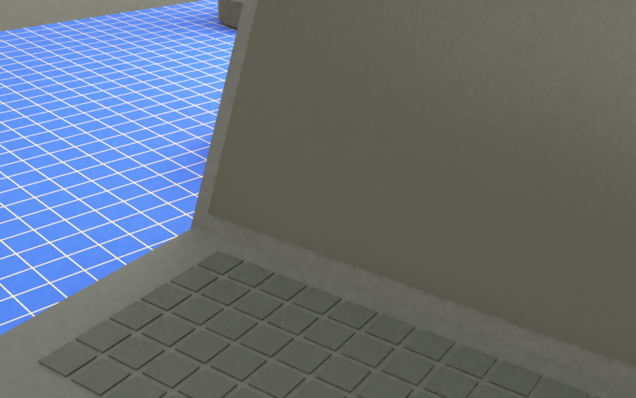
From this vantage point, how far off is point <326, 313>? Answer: 36.4 centimetres
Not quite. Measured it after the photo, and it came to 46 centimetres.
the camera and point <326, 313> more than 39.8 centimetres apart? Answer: Yes
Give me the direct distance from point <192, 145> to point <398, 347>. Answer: 34.5 centimetres
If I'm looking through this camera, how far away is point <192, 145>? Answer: 71.6 centimetres
